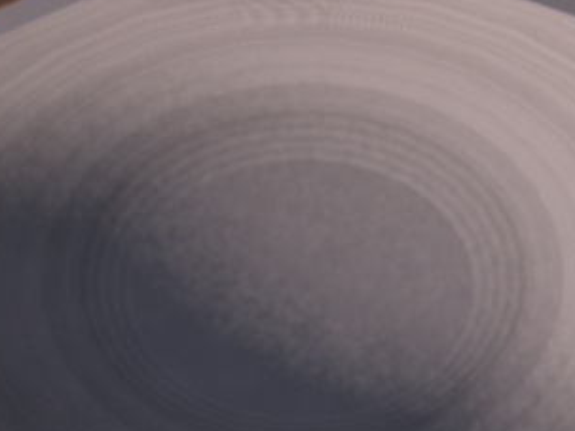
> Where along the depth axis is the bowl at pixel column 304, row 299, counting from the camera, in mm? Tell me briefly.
Close to 190 mm.
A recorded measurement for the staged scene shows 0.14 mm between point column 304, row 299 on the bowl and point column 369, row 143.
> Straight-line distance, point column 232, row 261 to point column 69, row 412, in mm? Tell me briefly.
Roughly 61 mm.
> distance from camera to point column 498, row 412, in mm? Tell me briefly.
205 mm from the camera.
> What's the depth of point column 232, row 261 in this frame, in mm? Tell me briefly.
183 mm from the camera.
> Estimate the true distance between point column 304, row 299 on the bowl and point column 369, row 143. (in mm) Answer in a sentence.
About 44 mm, going by the photo. Is 0.14 mm a typo?
